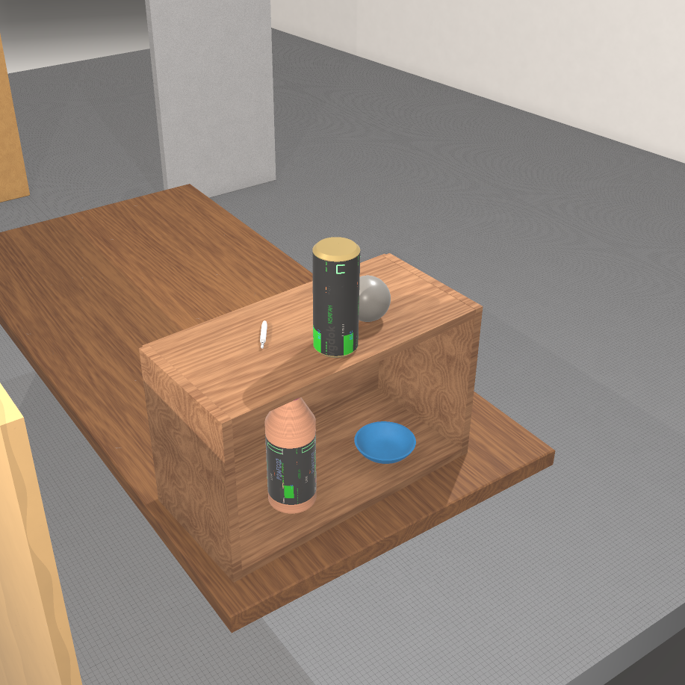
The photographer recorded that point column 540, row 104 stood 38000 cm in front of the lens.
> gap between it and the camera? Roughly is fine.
I think there's been a mix-up: it looks like 477 cm, not 38000 cm.
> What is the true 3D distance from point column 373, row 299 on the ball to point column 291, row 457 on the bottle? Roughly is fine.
Approximately 22 cm
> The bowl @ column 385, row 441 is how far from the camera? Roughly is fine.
Approximately 133 cm
